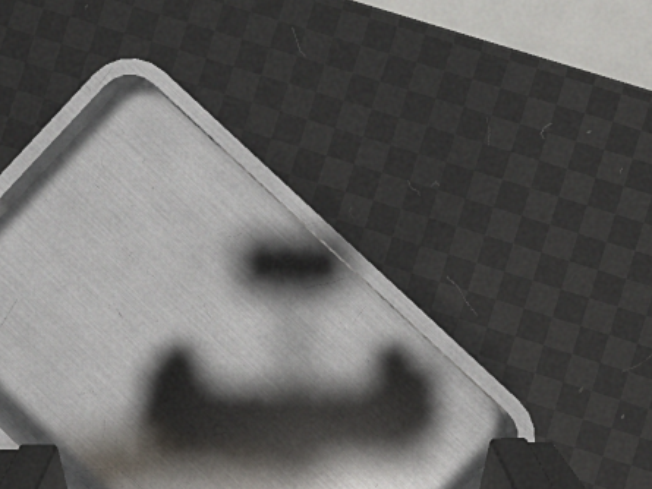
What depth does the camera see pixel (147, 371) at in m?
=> around 0.147 meters
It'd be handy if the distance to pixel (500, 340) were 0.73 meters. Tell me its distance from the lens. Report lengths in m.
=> around 0.156 meters
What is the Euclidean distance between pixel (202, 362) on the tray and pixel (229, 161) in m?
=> around 0.055 meters
